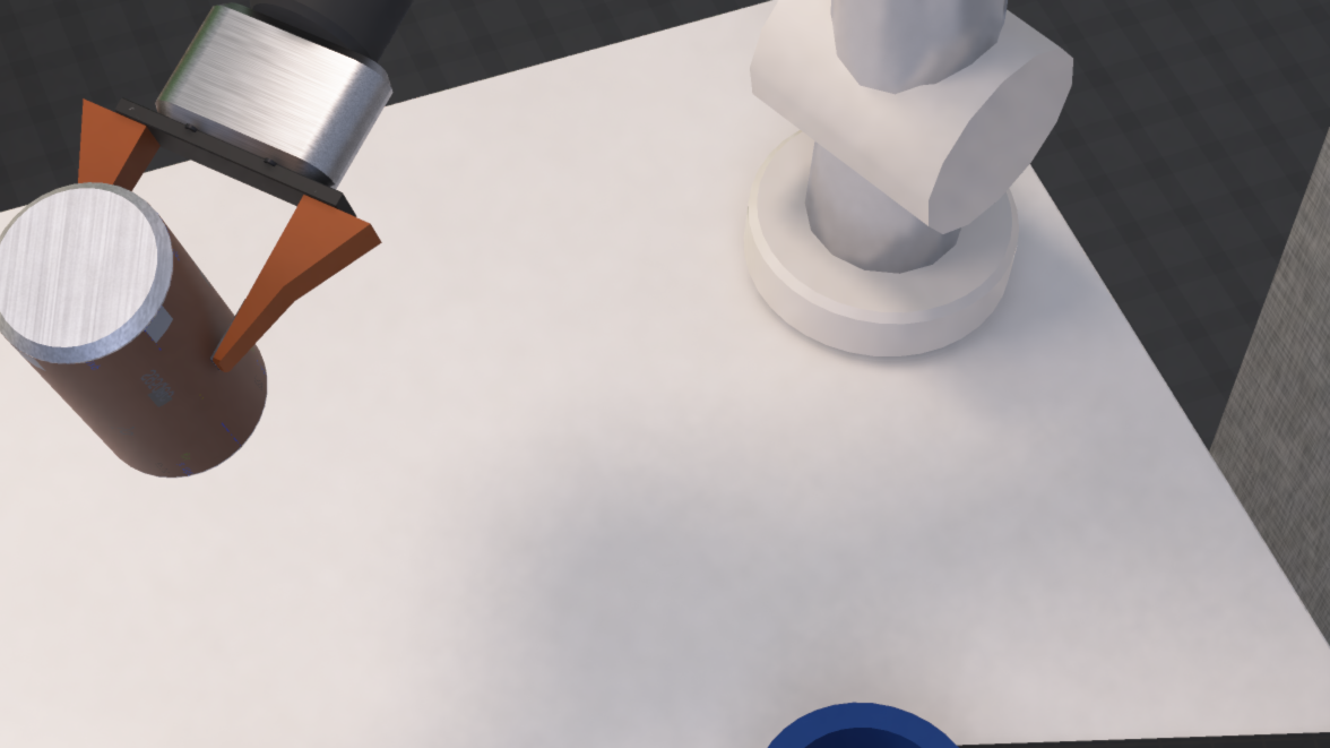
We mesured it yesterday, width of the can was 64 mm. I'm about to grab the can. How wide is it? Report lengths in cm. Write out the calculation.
True size = 6.4 cm (as stated)
Answer: 6.4 cm
